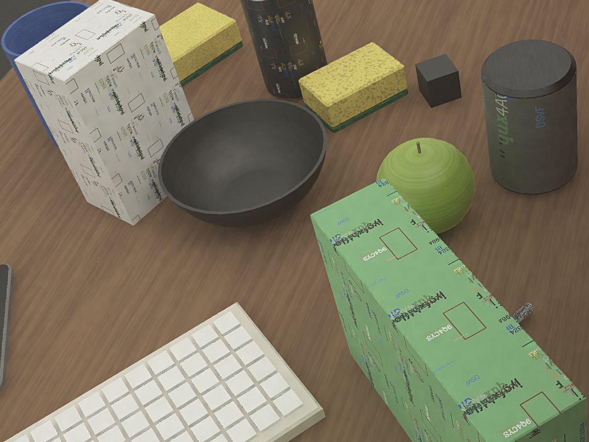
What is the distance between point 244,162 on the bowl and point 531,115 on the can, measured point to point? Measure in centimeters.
28.2 cm
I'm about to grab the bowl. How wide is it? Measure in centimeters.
14.7 cm
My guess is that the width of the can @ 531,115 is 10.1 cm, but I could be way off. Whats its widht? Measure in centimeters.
7.2 cm
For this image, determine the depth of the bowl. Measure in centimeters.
87.6 cm
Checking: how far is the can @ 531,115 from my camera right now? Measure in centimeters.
73 cm
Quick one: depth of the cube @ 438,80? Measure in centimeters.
88 cm
